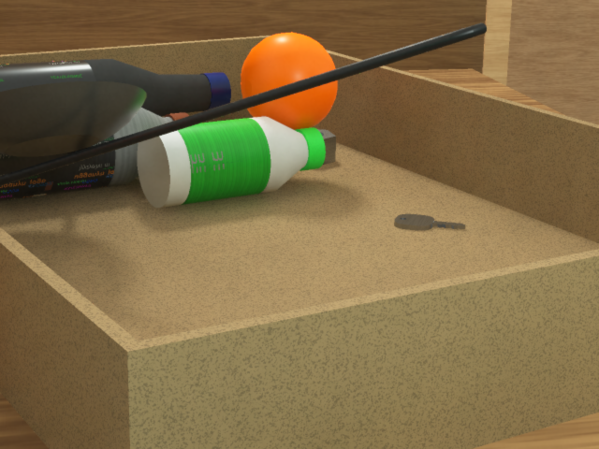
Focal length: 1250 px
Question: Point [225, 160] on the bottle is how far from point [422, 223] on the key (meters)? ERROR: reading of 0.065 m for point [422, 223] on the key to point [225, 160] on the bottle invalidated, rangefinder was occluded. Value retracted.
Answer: 0.138

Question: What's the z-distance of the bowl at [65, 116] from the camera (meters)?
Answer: 0.717

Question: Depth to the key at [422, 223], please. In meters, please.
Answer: 0.807

